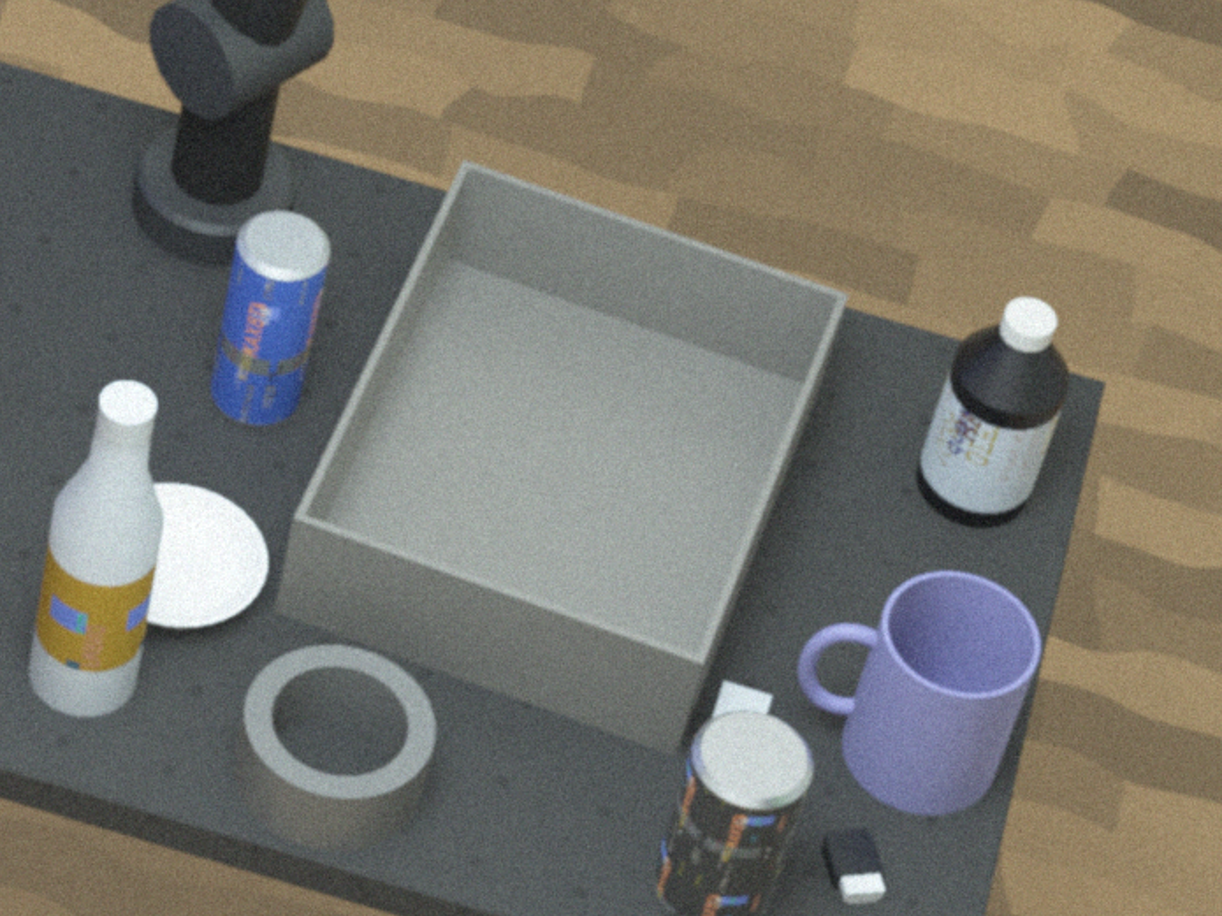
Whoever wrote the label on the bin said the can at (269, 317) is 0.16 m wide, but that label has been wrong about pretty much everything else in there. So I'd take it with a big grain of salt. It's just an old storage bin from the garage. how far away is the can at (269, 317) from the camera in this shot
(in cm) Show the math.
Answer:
Physical size ~ 5.2 cm
Edges: (225, 309), (314, 327)
Apparent size = sqrt((314 - 225)**2 + (327 - 309)**2) = 91 px
Focal length ~ 5450 px
Distance = focal length * physical size / apparent size = 5450 * 5.2 / 91 = 311.4 cm
